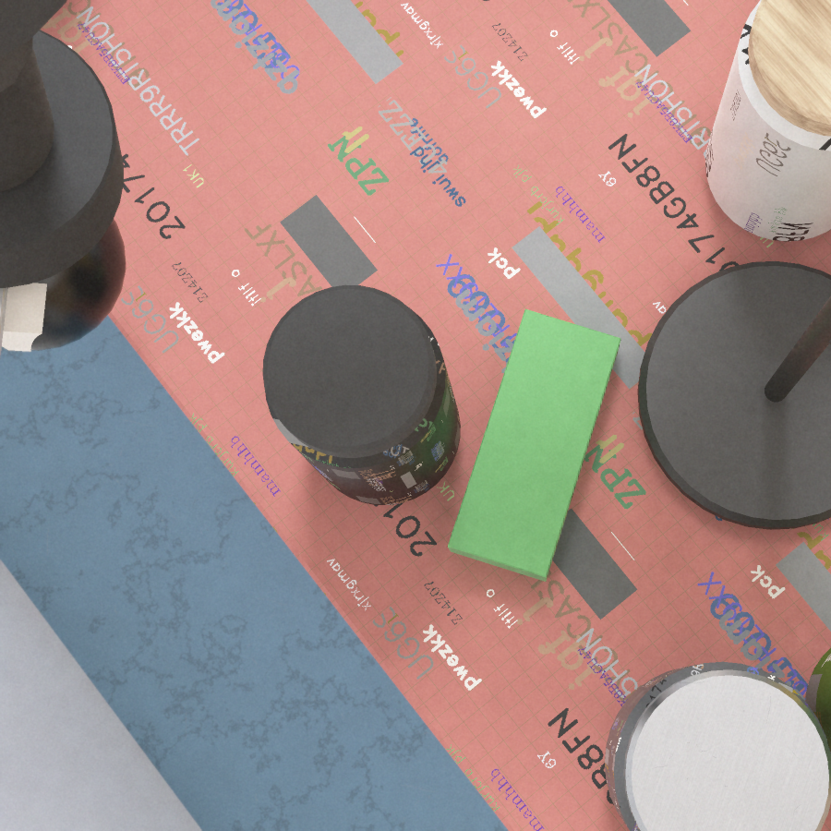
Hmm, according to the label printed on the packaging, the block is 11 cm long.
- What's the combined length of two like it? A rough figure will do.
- 22 cm.
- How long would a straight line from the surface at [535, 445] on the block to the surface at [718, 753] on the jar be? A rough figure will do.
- About 17 cm.
